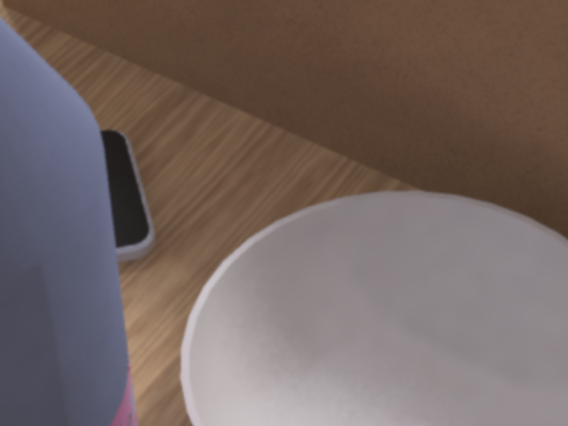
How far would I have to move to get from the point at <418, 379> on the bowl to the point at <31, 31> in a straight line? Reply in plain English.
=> About 11.1 inches, straight-line.
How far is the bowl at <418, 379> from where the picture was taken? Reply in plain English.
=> Estimated at 23.8 inches.
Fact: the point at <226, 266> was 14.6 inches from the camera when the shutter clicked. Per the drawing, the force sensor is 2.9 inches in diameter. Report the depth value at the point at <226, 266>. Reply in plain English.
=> It's 14.6 inches.
